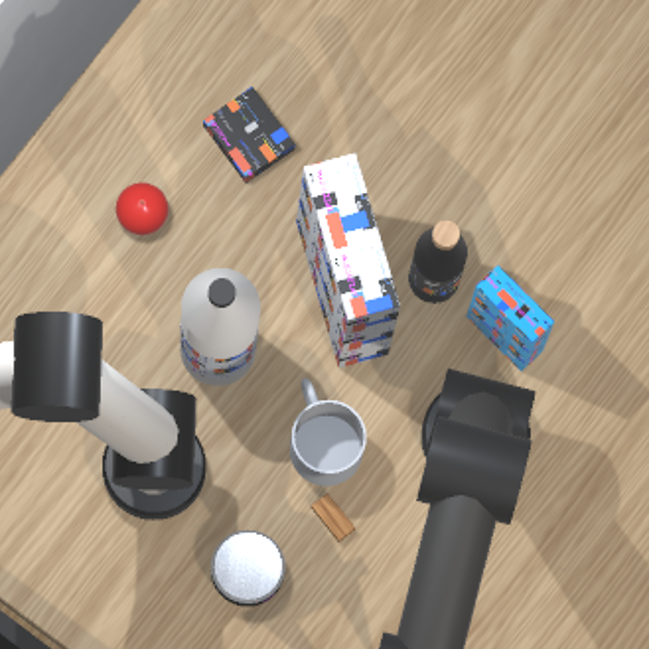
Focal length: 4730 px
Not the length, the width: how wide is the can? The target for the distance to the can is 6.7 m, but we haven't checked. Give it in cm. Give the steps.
Depth ≈ 541.5 cm
Edges: (221, 594), (273, 542)
Apparent size = √((273 − 221)² + (594 − 542)²) = 74 px
Physical size = depth × apparent size / focal length = 541.5 × 74 / 4730 = 8.5 cm
